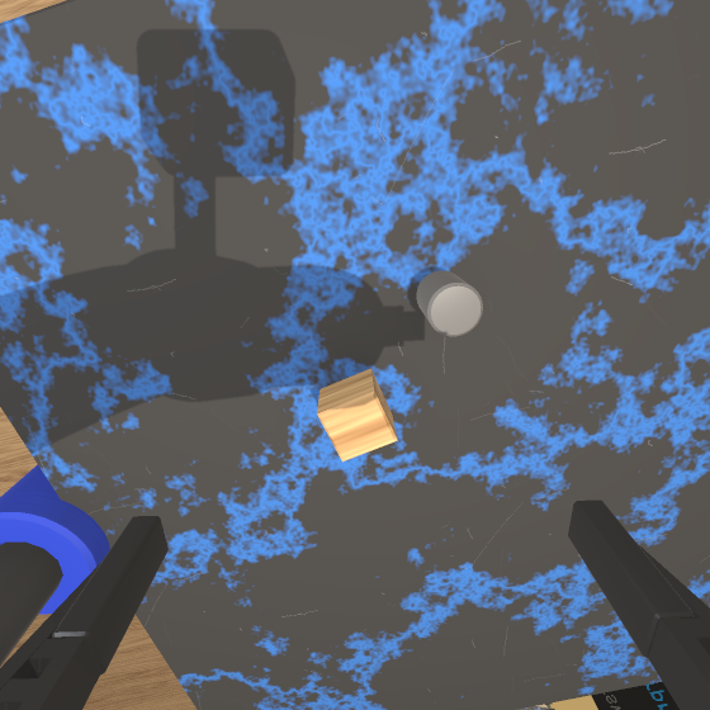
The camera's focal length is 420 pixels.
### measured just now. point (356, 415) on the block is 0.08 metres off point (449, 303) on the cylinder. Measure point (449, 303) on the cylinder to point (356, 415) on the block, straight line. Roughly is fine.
0.08 metres

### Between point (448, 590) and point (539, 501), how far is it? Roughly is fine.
0.11 metres

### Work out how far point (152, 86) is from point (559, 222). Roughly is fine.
0.23 metres

